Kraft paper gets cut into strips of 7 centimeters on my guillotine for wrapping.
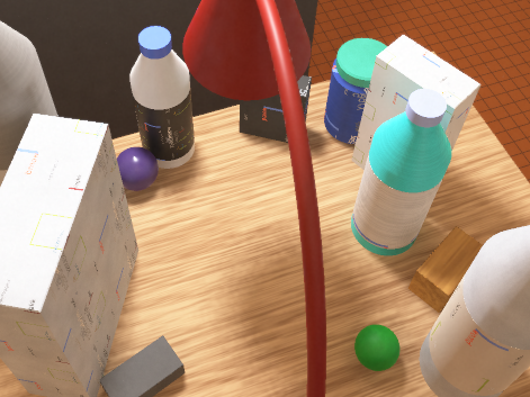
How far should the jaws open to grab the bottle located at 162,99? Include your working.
Depth ≈ 67.4 cm
Edge pixels: (133, 102), (190, 92)
Span in pixels = √((190 − 133)² + (102 − 92)²) = 58 px
Focal length ≈ 690 px
Actual span = depth × span in pixels ÷ focal length = 67.4 × 58 ÷ 690 = 5.7 cm
